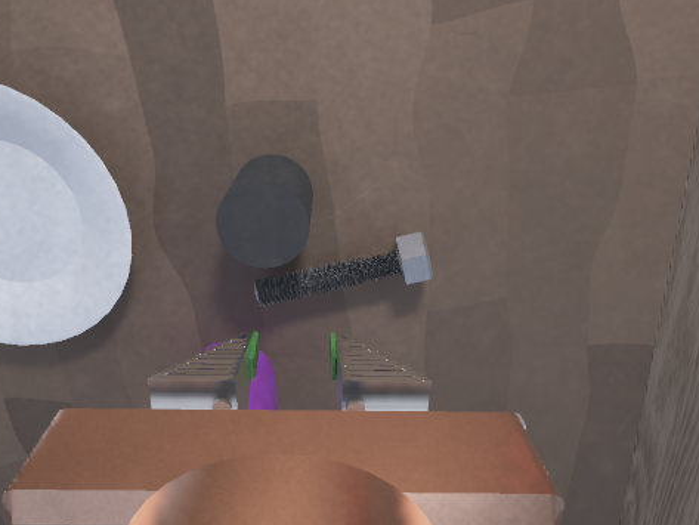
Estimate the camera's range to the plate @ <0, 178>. 261 mm
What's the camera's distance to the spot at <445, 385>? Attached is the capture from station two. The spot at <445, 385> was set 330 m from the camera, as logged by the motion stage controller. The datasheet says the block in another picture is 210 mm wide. It looks closer to 332 mm, so I'd double-check that 330 m.
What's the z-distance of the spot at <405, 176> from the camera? 272 mm
